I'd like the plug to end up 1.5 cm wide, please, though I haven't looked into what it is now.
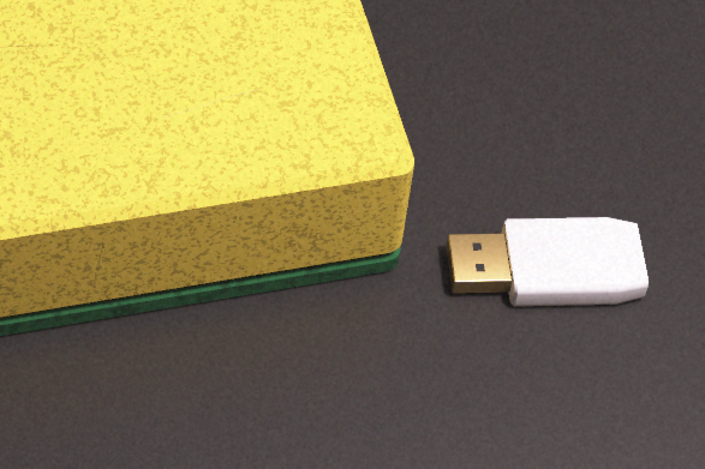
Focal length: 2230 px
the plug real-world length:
4 cm
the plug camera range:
45.9 cm
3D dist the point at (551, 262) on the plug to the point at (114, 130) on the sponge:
9.6 cm
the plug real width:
1.9 cm
